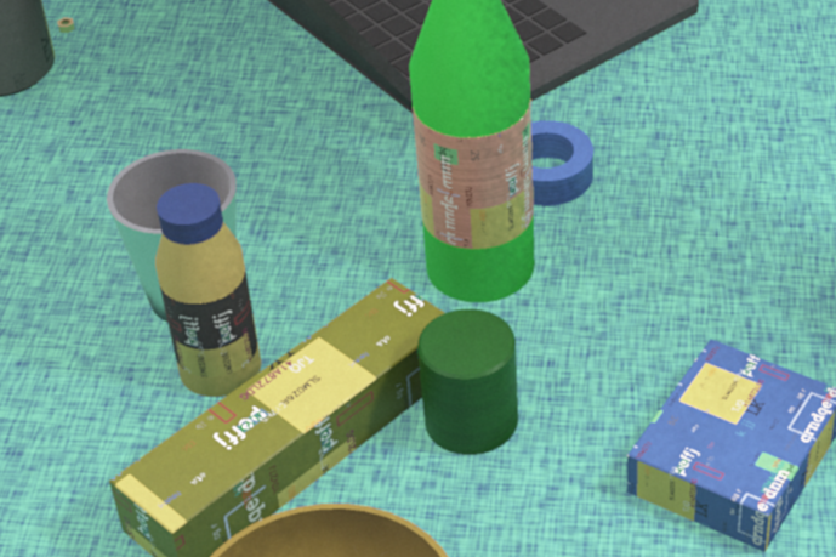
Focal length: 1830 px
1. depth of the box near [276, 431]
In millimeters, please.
872
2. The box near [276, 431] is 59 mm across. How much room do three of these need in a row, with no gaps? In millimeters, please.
177
